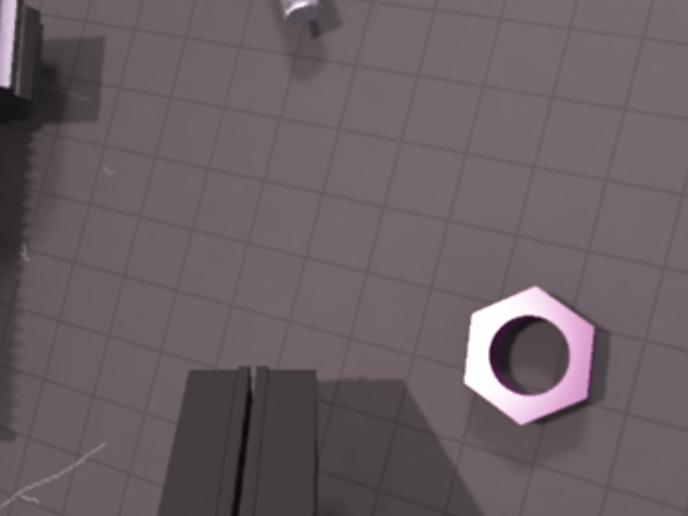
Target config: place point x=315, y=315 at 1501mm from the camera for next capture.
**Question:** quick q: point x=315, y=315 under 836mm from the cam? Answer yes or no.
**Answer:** Yes.

